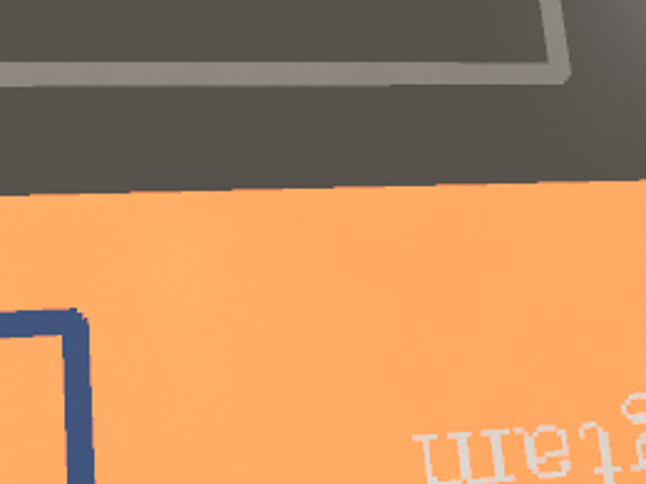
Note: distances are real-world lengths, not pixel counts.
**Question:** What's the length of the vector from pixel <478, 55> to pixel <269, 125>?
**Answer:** approx. 1.4 in

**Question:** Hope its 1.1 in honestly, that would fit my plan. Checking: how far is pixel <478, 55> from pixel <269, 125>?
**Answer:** approx. 1.4 in

